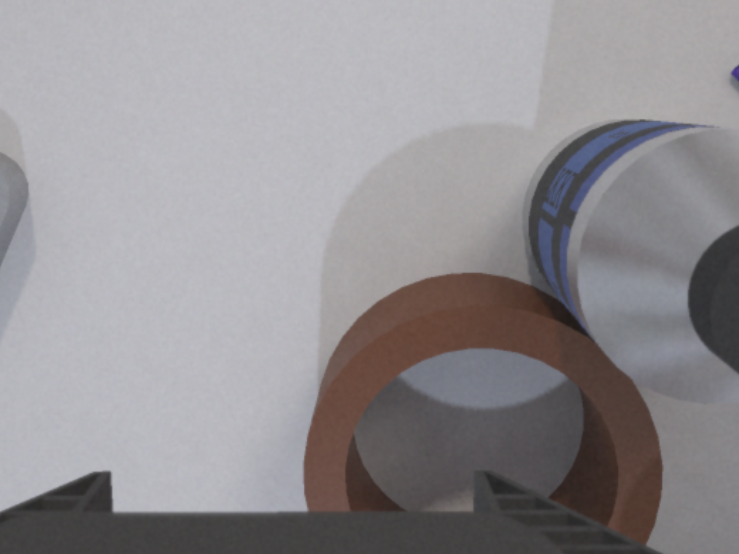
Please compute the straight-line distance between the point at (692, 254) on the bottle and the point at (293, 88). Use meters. Approx. 0.149 m.
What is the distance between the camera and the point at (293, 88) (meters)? Approx. 0.29 m.
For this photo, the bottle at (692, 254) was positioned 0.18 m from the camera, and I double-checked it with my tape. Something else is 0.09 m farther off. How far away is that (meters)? 0.27 m.
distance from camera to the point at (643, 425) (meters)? Approx. 0.254 m.
